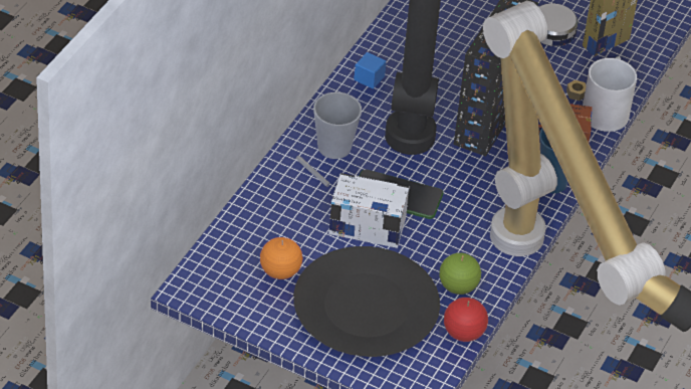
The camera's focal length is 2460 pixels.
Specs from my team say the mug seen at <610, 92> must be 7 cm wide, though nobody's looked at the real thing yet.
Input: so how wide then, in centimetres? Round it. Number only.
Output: 8
